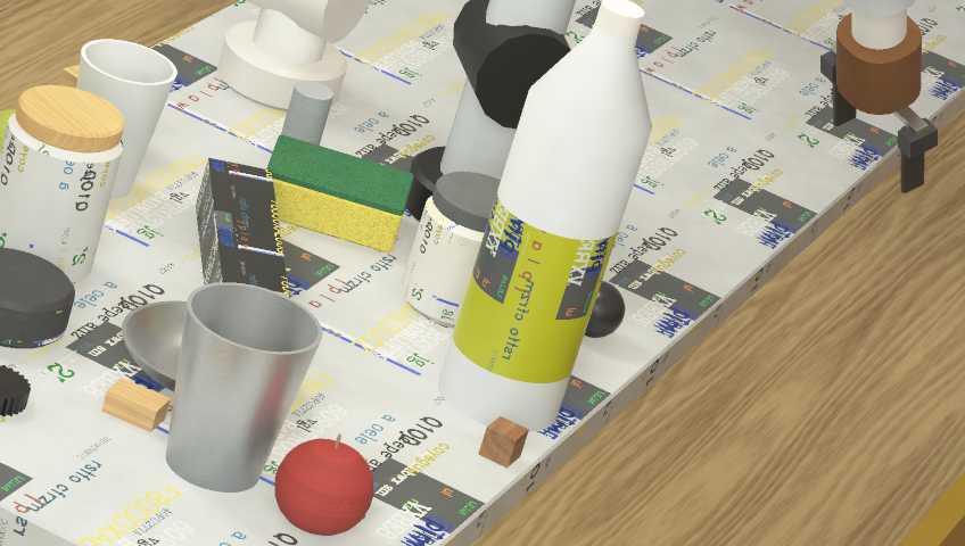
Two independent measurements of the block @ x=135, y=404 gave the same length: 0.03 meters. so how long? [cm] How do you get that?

Actual size ≈ 3.0 cm (your figure)
Answer: 3.0 cm
